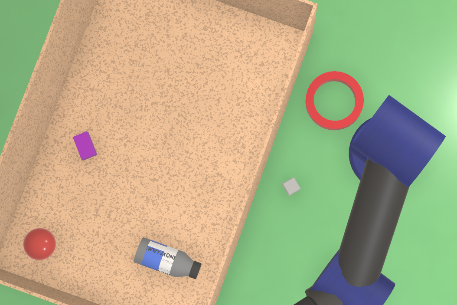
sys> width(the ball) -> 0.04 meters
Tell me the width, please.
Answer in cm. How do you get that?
Real span ~ 4.0 cm (your figure)
So the width is 4.0 cm.
